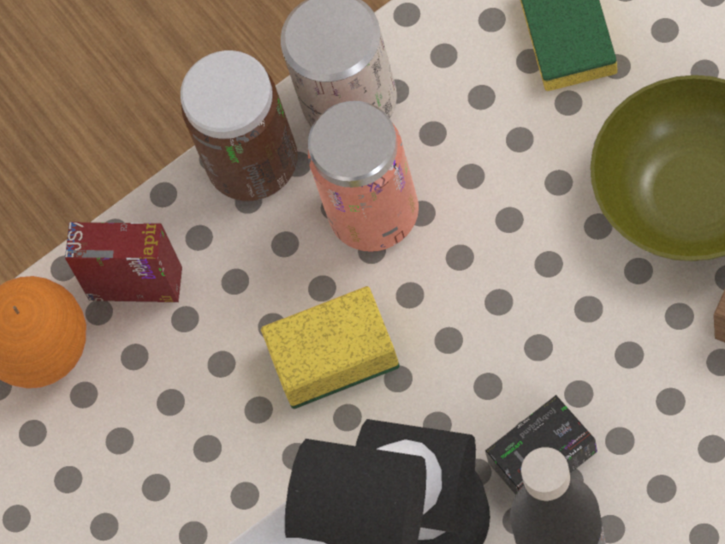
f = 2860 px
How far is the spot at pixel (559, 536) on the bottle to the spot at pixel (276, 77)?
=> A straight line from the spot at pixel (559, 536) on the bottle to the spot at pixel (276, 77) would be 4.7 ft long.
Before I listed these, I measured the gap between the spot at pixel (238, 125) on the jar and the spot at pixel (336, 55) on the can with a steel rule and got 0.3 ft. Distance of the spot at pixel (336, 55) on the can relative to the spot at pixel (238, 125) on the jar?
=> Measured point to point, the spot at pixel (238, 125) on the jar and the spot at pixel (336, 55) on the can are 0.3 ft apart.
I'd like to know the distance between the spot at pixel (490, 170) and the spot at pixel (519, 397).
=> The 3D distance between the spot at pixel (490, 170) and the spot at pixel (519, 397) comes to 0.6 ft.
